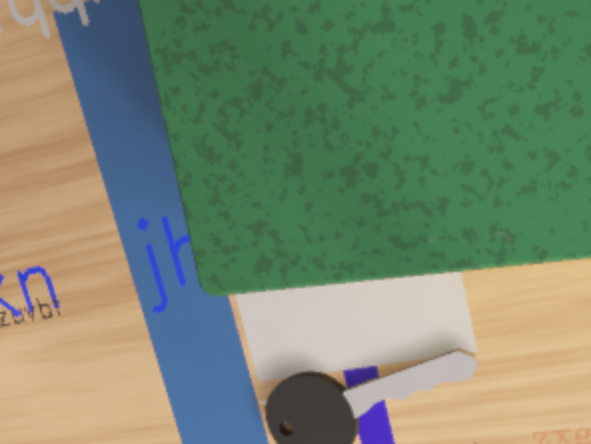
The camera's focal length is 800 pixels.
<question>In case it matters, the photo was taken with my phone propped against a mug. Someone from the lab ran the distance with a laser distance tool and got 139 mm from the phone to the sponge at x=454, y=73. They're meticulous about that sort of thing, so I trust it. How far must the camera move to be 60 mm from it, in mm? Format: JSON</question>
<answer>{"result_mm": 79}</answer>
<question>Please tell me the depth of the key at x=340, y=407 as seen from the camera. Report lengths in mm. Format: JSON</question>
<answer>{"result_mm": 200}</answer>
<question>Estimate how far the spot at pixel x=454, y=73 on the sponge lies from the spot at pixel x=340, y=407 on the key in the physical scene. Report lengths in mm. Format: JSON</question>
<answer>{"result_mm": 96}</answer>
